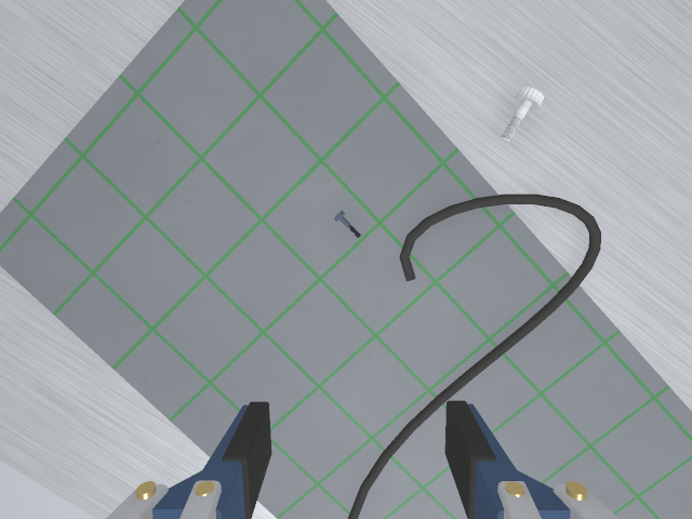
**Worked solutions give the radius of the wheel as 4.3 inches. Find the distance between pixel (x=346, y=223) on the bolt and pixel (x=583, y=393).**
7.5 inches.

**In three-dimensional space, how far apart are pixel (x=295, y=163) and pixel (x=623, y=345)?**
9.3 inches.

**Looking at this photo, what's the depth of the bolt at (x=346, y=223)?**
9.3 inches.

